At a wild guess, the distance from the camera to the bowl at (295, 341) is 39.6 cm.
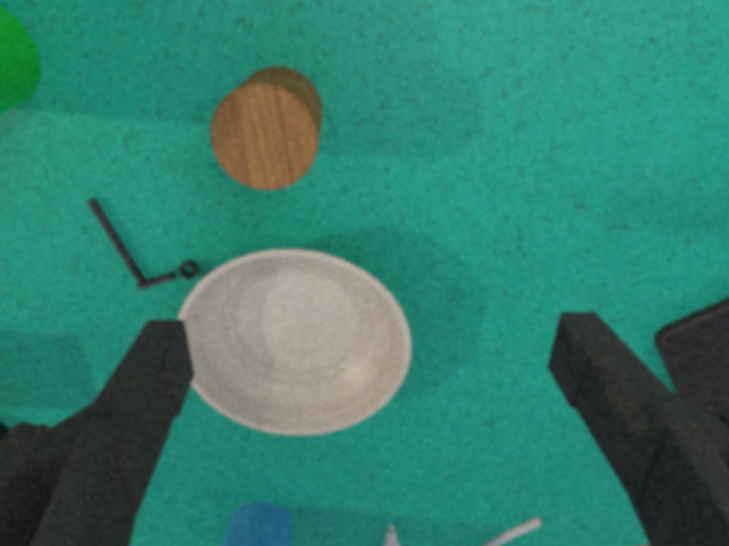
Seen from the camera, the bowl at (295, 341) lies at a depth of 28.7 cm.
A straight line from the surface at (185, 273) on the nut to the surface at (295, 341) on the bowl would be 7.5 cm long.
